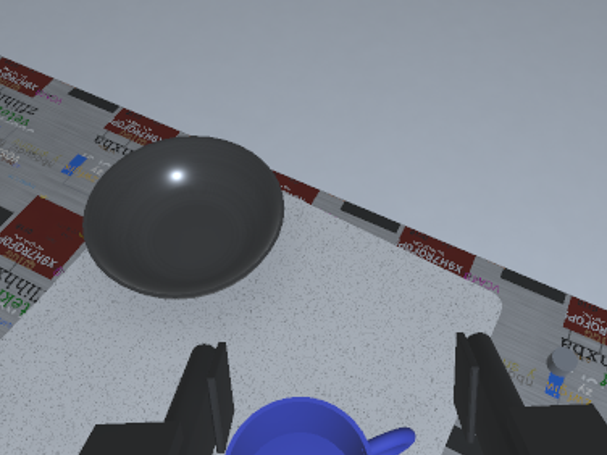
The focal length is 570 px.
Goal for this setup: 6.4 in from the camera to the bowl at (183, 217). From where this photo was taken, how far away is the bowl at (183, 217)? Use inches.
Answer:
20 in.
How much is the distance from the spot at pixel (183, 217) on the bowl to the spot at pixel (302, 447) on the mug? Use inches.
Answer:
8.8 in.
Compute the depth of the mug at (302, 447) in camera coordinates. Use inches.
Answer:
15.8 in.
